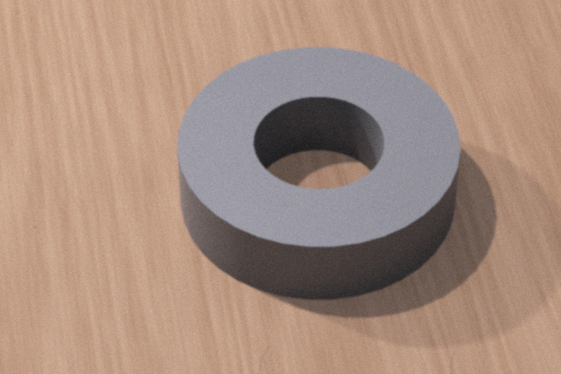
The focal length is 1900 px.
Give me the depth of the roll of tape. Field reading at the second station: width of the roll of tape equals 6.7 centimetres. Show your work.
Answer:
Physical size: about 6.7 cm, as given
Endpoints: (178, 173), (457, 173)
Size in pixels = 457 - 178 = 279 px
Distance from the camera = focal length * physical size / size in pixels = 1900 * 6.7 / 279 = 45.6 cm
